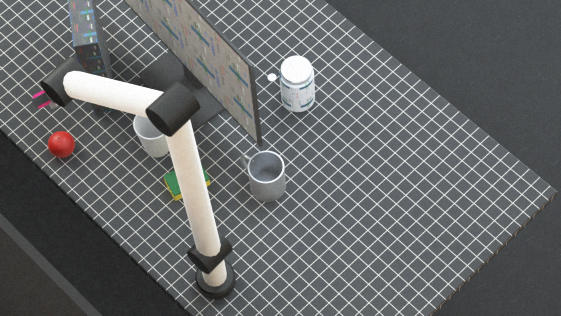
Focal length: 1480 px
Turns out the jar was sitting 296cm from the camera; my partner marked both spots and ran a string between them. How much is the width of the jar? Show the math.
Distance ≈ 296.0 cm, as given
Opposite edges: (280, 84), (314, 83)
Size in pixels = sqrt((314 - 280)^2 + (84 - 83)^2) = 34 px
Actual size = distance * size in pixels / focal length = 296.0 * 34 / 1480 = 6.8 cm
